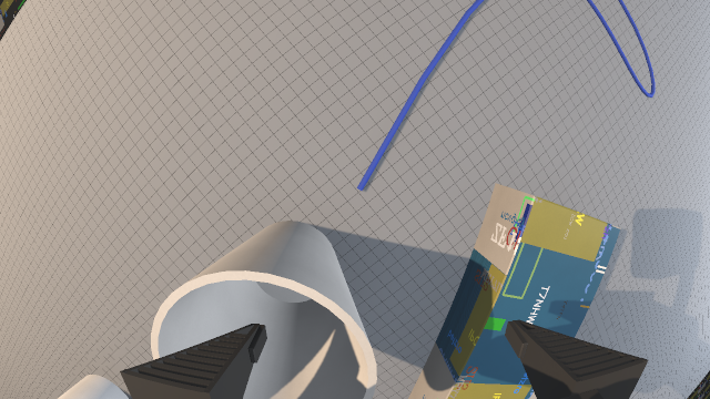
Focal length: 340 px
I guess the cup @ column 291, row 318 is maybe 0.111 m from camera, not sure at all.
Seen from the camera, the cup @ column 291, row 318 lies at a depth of 0.19 m.
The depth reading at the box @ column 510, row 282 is 0.166 m.
